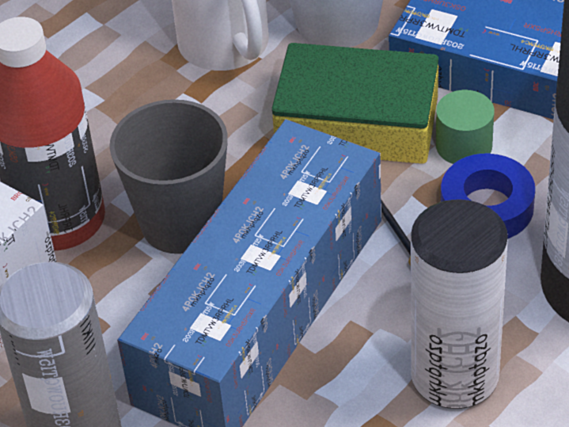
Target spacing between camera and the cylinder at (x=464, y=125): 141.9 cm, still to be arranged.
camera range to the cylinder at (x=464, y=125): 113.5 cm
